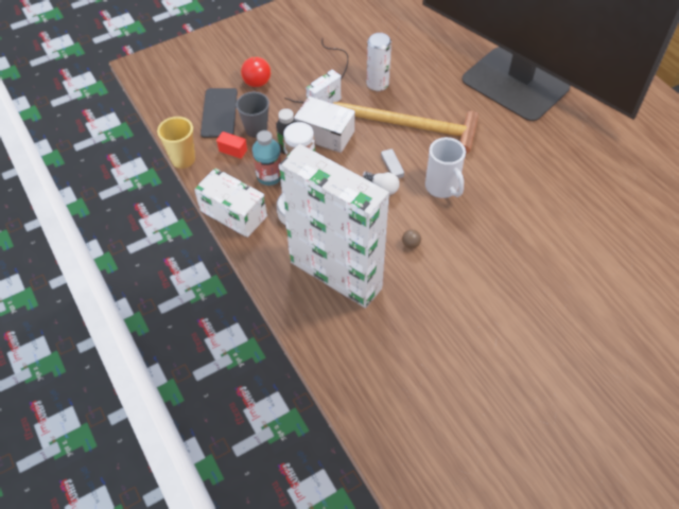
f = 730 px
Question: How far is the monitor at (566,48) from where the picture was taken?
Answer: 159 cm.

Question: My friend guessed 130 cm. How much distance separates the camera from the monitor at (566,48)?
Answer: 159 cm.

